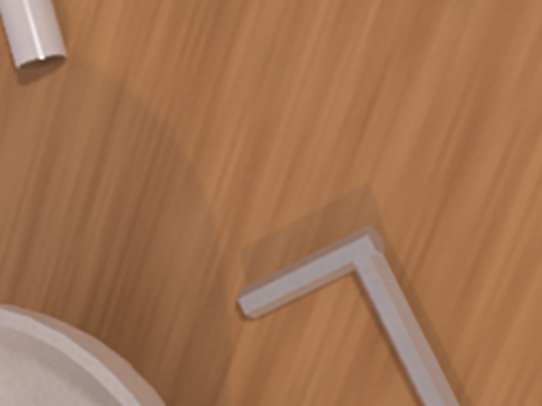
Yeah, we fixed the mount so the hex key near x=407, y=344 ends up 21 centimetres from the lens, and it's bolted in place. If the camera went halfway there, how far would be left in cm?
Going by the figure you gave, it's 10.5 centimetres.

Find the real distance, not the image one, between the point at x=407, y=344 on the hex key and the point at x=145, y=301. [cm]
It comes to 6.6 centimetres.

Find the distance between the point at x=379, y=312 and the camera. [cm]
21.2 centimetres.

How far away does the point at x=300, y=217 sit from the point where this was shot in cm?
Depth: 22.3 centimetres.

